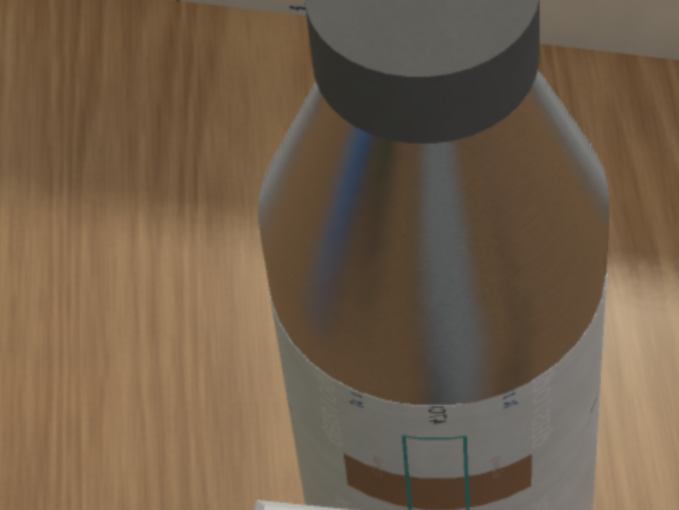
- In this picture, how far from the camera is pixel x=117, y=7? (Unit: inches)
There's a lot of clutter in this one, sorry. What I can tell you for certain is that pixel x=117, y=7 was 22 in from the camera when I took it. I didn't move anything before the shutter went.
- It's 22 in, as stated.
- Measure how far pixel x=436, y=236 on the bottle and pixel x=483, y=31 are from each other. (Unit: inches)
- I get 1.4 in.
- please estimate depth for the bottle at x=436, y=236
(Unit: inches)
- It's 13.1 in away.
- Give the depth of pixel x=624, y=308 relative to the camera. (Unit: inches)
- The depth is 19.3 in.
